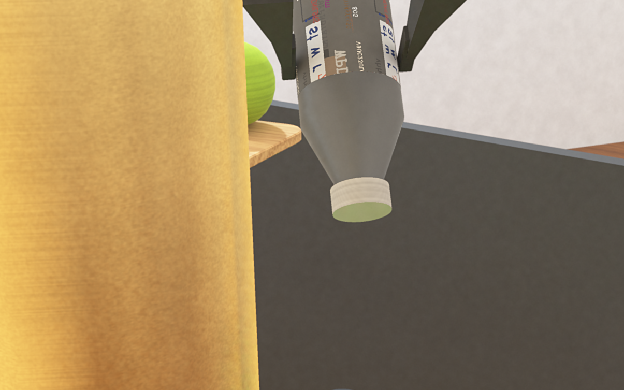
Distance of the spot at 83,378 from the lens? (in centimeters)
23 cm
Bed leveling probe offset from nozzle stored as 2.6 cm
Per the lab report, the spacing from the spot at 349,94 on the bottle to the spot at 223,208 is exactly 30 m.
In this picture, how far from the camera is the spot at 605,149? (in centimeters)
470 cm
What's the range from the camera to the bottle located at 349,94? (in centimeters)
53 cm
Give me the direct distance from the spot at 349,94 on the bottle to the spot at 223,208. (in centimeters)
30 m can't be right. It looks like about 30 cm.
